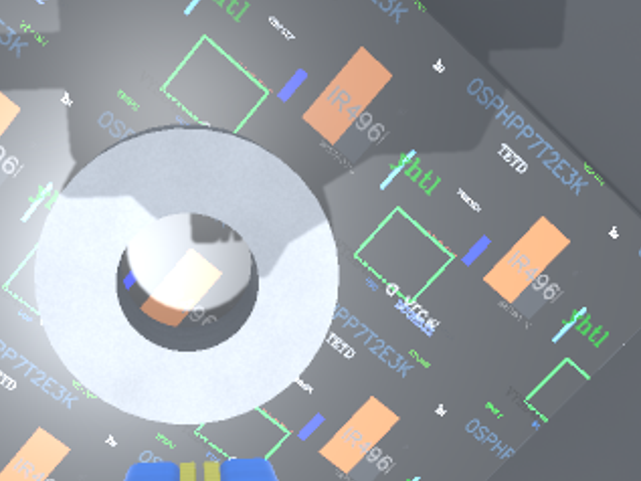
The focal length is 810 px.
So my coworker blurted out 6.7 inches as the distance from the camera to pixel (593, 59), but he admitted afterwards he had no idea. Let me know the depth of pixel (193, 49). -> 7.4 inches
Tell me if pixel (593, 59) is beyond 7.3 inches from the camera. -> yes
